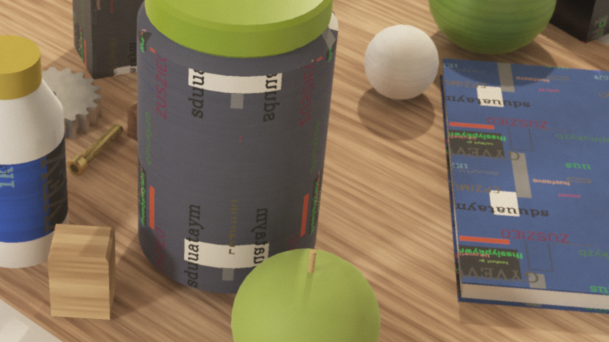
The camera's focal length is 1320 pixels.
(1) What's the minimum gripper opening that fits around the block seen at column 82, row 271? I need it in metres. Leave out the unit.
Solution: 0.029
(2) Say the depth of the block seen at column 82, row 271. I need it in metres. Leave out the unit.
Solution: 0.553
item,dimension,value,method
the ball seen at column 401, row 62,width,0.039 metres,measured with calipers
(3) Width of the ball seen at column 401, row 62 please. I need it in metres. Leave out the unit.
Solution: 0.039
